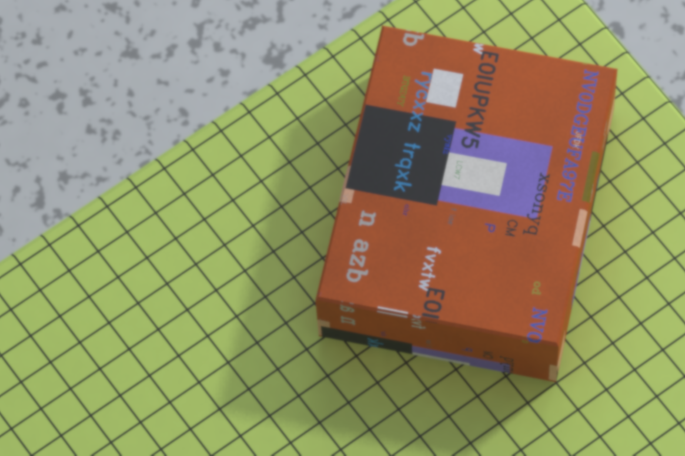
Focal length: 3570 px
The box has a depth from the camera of 96.7 centimetres.
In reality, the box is 6.7 centimetres wide.
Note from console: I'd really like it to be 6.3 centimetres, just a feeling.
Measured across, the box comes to 6.7 centimetres.
